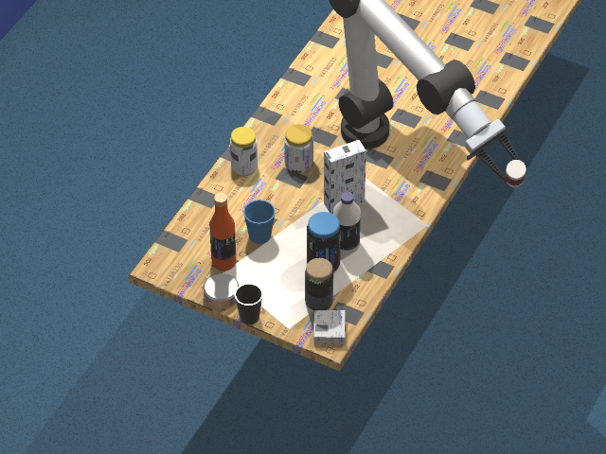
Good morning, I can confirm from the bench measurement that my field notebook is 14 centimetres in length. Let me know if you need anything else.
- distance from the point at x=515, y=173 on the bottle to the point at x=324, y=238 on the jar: 48 centimetres
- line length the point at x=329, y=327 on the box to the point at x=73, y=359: 117 centimetres
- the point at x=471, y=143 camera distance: 467 centimetres
